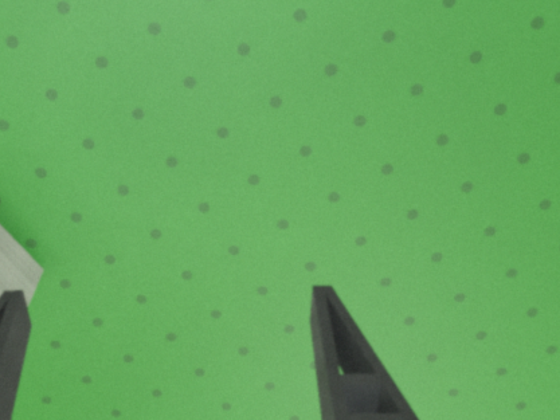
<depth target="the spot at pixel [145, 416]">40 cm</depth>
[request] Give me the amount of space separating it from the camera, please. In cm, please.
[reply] 40 cm
